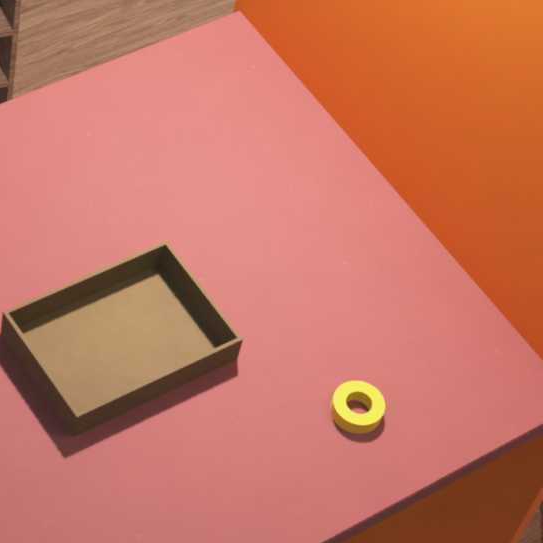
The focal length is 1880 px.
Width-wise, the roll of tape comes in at 0.06 metres.
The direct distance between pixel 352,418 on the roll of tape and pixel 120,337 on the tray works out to 0.29 metres.
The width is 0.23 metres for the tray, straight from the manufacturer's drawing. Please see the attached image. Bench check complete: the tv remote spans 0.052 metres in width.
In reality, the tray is 0.23 metres wide.
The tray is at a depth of 2.17 metres.
